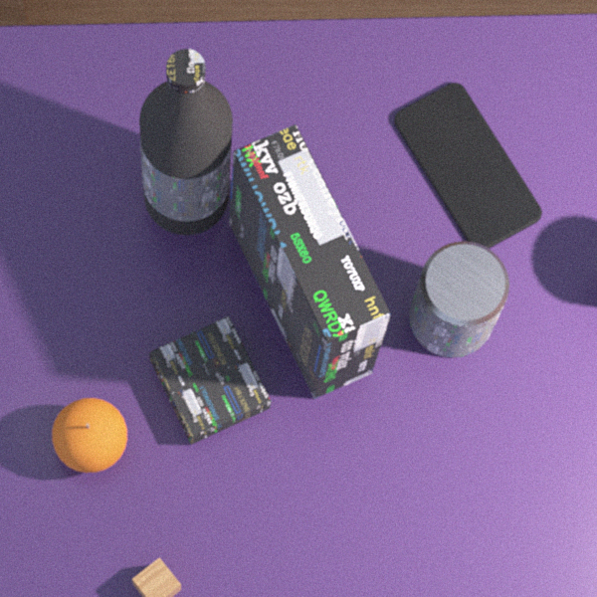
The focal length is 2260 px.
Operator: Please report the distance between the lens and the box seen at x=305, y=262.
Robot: Approx. 180 cm
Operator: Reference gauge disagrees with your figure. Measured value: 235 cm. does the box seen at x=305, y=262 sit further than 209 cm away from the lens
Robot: Yes
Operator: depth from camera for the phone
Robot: Approx. 263 cm
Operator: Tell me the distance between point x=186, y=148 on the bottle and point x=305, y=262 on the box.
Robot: Approx. 17 cm
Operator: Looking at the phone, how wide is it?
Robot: Approx. 9 cm
